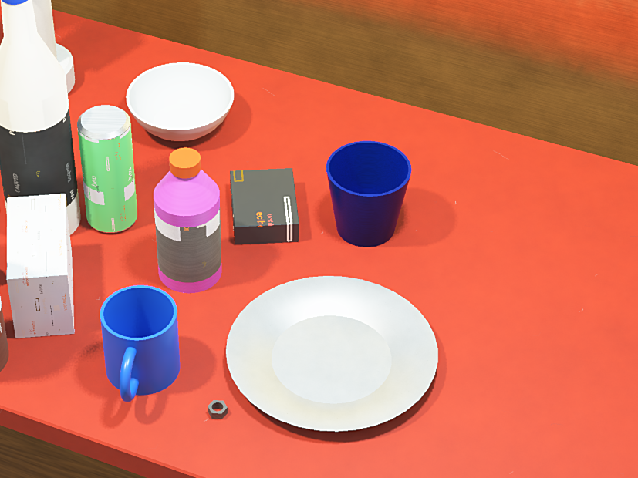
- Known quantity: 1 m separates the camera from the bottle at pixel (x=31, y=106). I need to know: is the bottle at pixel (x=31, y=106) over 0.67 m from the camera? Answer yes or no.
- yes
